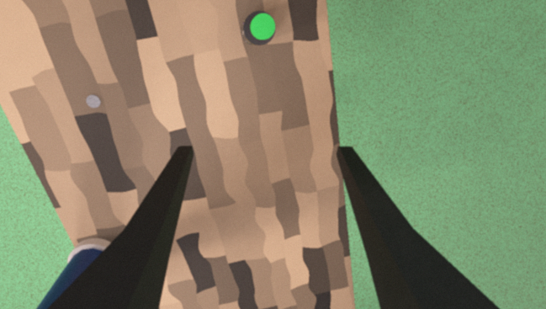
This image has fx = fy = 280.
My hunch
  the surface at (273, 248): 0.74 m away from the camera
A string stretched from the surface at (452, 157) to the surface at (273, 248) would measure 1.601 m.
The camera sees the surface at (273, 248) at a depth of 0.609 m.
